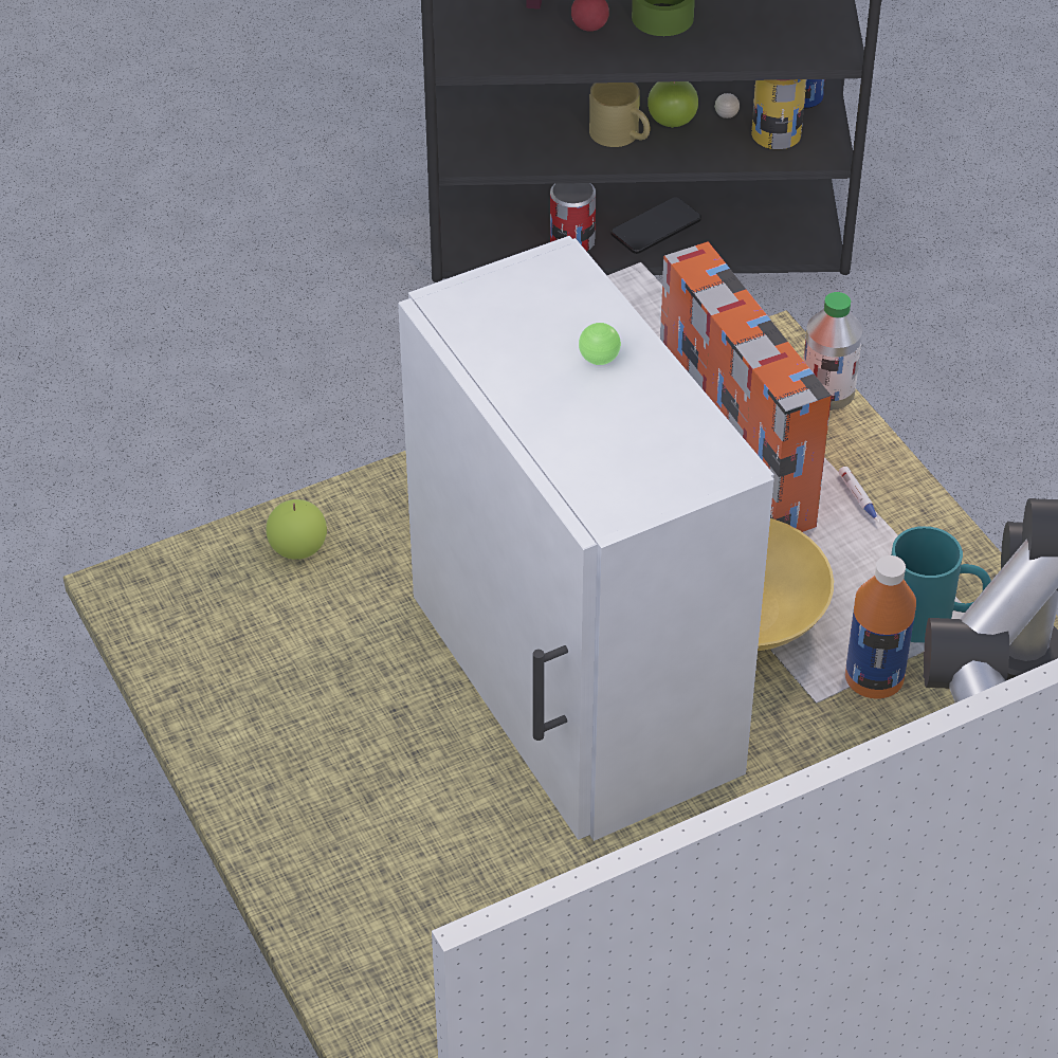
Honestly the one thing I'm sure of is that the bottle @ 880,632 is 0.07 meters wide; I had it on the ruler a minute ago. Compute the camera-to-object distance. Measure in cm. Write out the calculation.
Real span = 7.0 cm, as given
Opposite edges: (852, 622), (911, 631)
Apparent span = sqrt((911 - 852)^2 + (631 - 622)^2) = 60 px
Focal length ≈ 2590 px
Distance from the camera = focal length * real span / apparent span = 2590 * 7.0 / 60 = 302.2 cm
